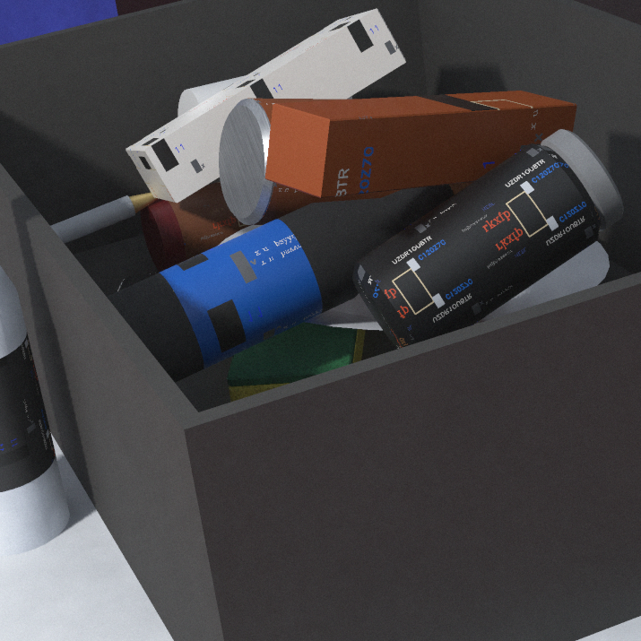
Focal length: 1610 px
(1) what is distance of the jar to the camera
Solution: 0.851 meters
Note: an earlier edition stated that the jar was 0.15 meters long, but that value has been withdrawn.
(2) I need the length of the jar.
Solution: 0.146 meters
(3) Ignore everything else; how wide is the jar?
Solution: 0.063 meters
